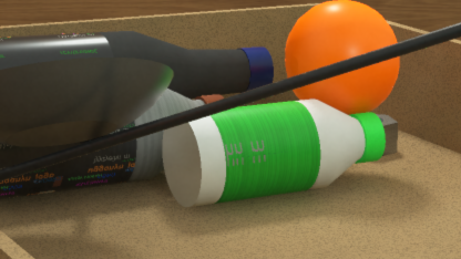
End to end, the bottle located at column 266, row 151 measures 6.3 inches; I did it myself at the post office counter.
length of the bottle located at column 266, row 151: 6.3 inches.
